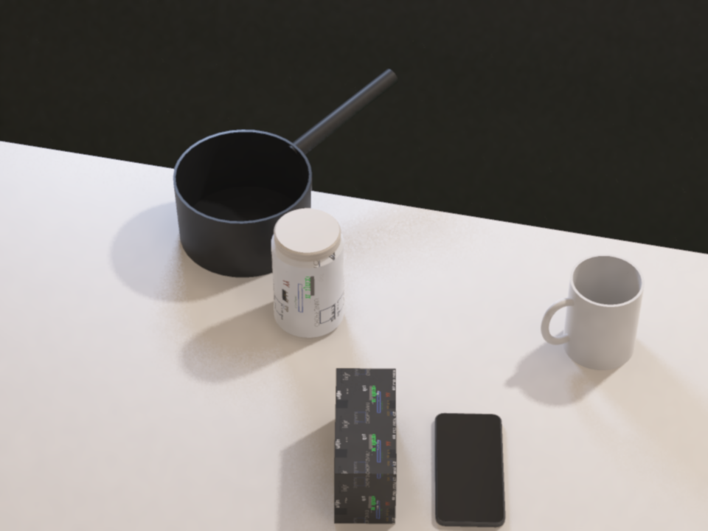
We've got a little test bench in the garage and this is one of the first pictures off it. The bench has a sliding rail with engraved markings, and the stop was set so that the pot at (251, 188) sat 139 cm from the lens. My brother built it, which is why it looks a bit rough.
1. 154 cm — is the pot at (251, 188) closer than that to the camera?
yes
